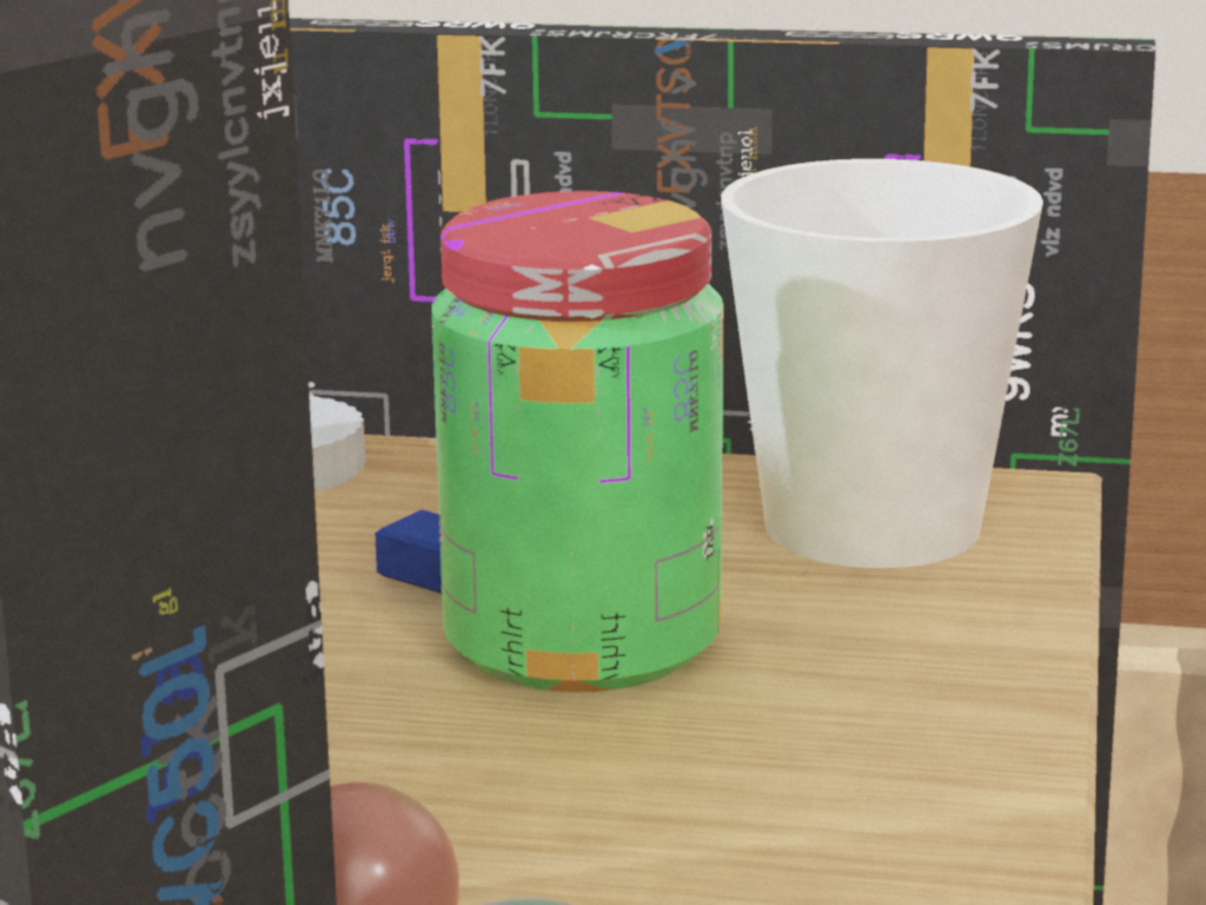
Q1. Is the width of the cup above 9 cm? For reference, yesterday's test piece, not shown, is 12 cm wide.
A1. No.

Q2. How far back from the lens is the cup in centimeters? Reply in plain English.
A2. 67 cm.

